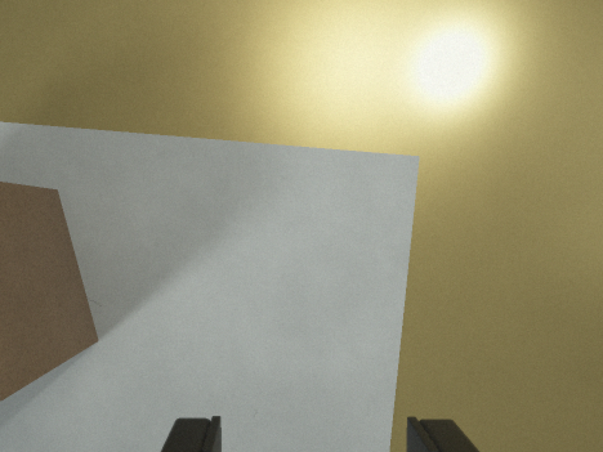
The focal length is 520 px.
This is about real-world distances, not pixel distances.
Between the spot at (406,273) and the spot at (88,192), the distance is 0.178 metres.
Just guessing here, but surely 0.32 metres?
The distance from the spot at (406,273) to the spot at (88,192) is 0.178 metres.
